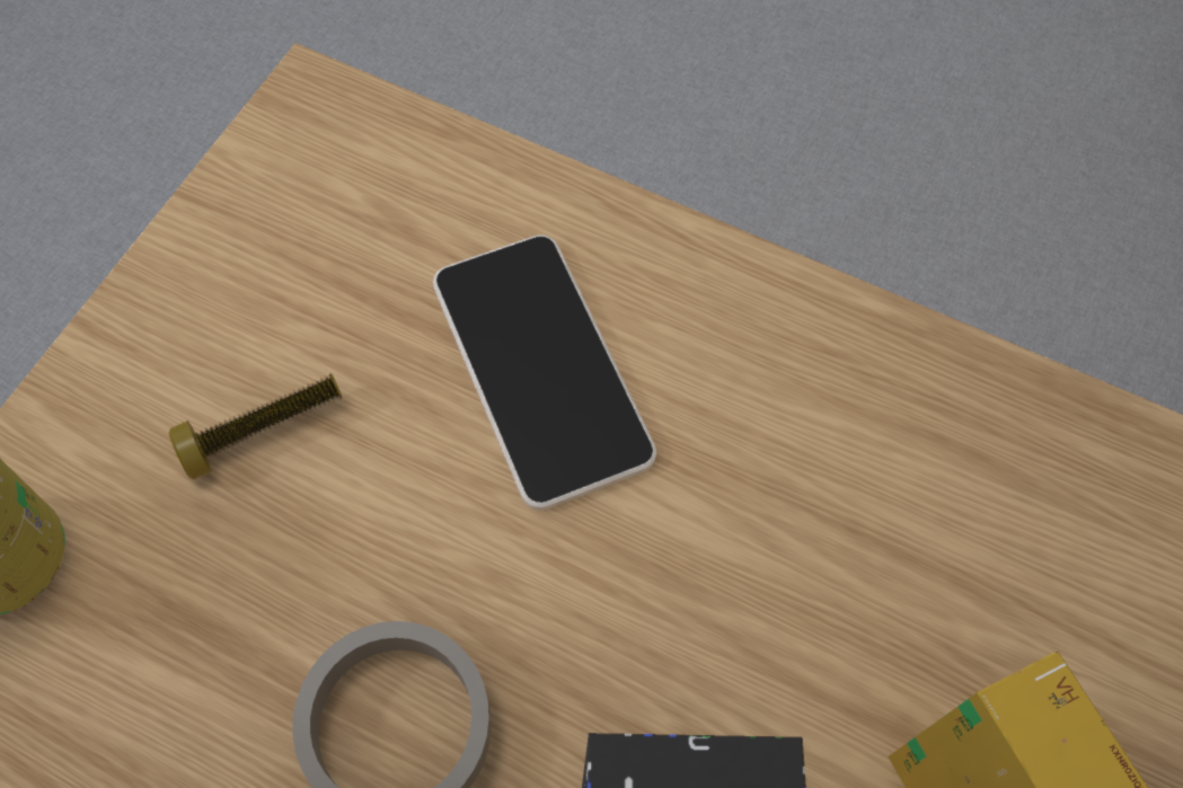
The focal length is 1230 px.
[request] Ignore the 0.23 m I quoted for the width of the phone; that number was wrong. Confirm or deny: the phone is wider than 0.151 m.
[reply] No.
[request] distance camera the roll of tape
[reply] Approx. 0.602 m.
